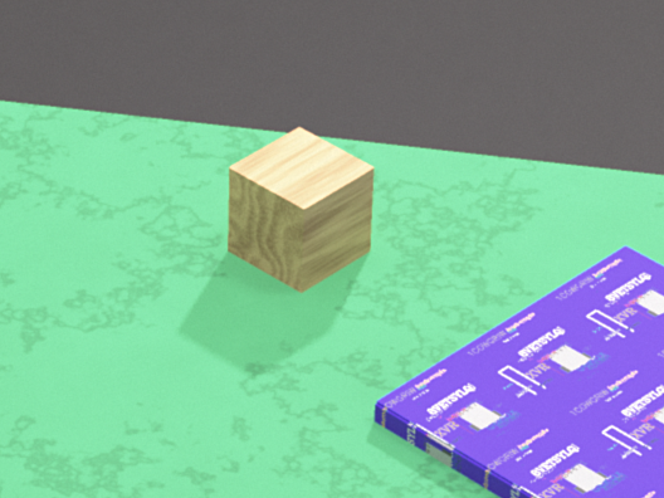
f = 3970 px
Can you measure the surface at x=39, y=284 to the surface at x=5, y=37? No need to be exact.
about 1.4 m
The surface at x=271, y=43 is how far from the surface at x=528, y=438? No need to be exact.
about 1.5 m
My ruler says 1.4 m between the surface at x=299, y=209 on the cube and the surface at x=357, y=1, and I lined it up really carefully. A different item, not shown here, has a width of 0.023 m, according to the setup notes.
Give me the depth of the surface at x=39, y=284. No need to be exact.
about 1.5 m
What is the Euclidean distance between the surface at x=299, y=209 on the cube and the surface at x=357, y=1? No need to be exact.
1.4 m
